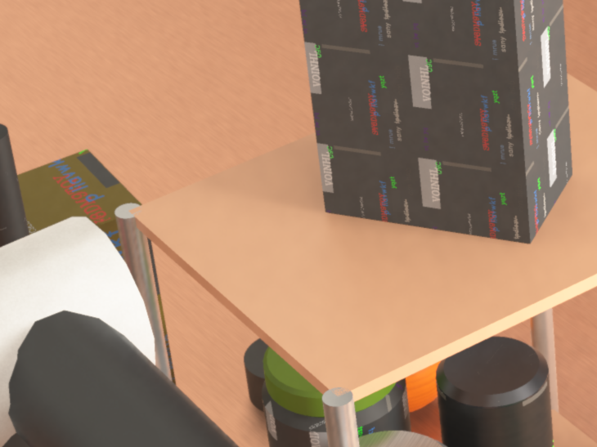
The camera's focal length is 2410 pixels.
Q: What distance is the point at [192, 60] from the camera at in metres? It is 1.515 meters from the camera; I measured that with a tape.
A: 1.515 meters.
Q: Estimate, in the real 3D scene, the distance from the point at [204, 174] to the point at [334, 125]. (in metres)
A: 0.461 meters.
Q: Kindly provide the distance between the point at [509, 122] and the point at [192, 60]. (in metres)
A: 0.626 meters.
